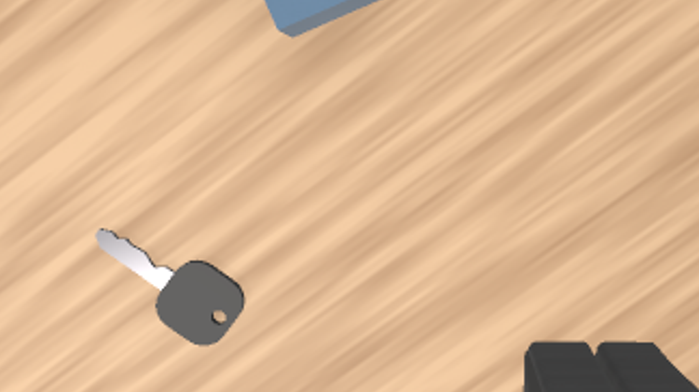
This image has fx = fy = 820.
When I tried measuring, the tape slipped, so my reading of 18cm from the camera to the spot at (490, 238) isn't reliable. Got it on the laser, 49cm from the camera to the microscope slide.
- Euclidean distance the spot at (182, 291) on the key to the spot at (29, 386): 5cm
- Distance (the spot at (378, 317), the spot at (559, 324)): 5cm
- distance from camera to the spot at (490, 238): 22cm
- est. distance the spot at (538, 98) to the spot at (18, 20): 14cm
